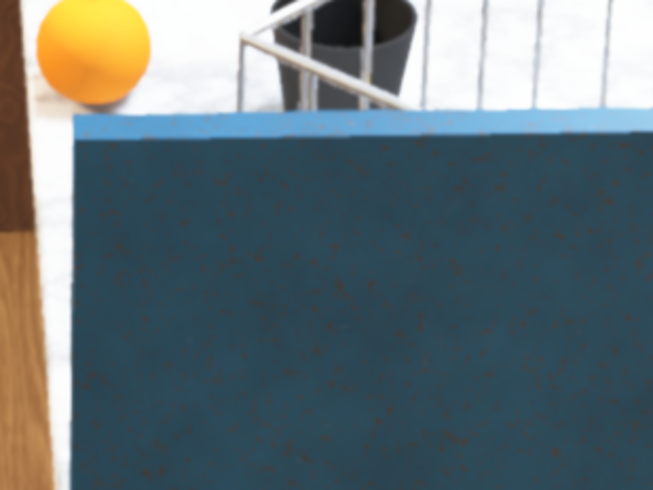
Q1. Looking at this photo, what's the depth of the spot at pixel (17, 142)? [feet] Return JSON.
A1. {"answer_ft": 13.5}

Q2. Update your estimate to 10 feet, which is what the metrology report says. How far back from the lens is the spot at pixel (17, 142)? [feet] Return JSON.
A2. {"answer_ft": 10}

